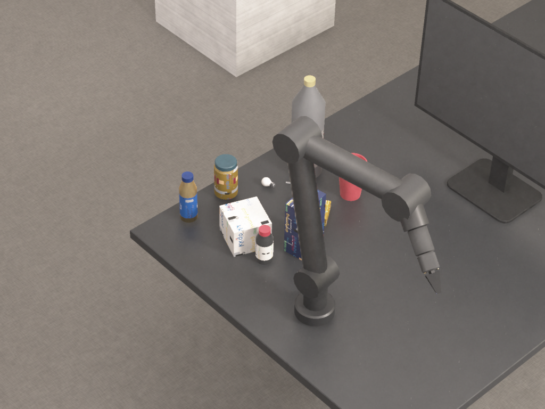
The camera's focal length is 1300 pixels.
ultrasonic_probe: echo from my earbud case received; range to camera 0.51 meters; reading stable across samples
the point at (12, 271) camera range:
4.2 meters
